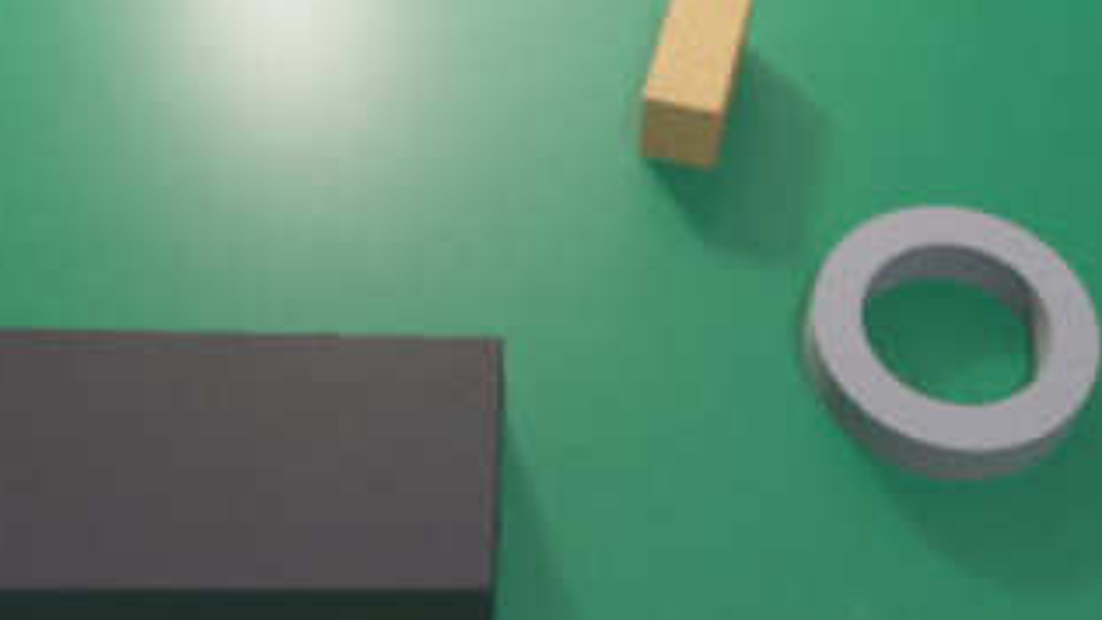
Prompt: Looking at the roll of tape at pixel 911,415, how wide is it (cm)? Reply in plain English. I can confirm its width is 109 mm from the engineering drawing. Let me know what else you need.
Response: From what you told me, 10.9 cm.

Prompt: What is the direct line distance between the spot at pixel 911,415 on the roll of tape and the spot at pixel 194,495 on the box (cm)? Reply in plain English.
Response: I get 24.9 cm.

